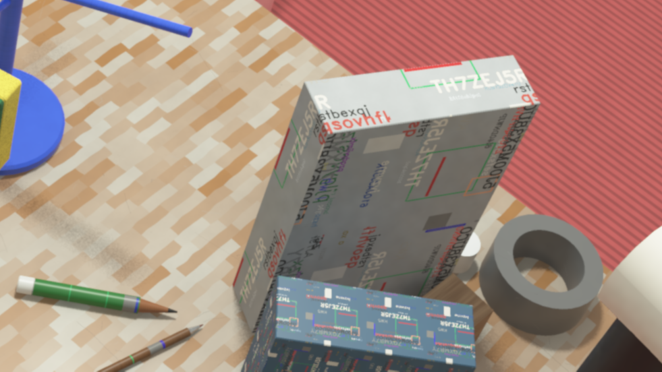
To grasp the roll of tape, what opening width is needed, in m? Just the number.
0.11
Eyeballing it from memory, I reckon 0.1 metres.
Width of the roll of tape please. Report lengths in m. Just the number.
0.11
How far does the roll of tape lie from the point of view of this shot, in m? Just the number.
1.58
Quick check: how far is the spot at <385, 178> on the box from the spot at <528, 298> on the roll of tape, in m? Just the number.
0.26
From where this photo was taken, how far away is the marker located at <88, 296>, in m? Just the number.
1.49
